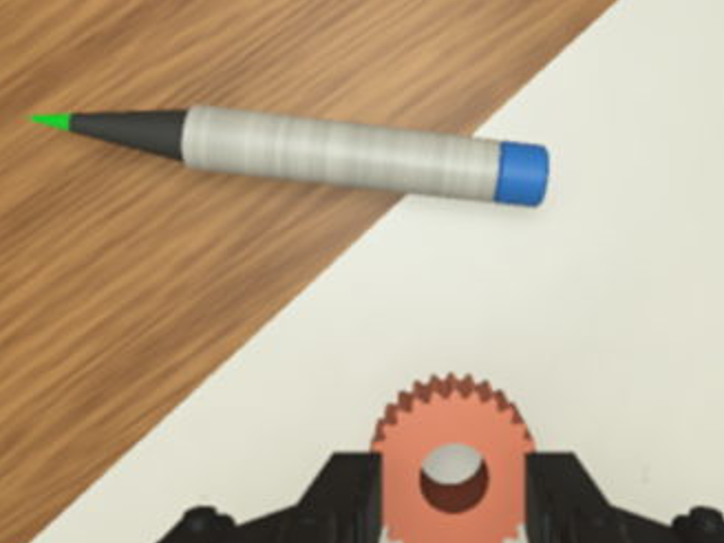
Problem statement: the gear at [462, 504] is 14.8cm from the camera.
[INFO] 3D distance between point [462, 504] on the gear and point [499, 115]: 8.1cm
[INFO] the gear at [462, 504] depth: 14.8cm
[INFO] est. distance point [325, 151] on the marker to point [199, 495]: 7.9cm
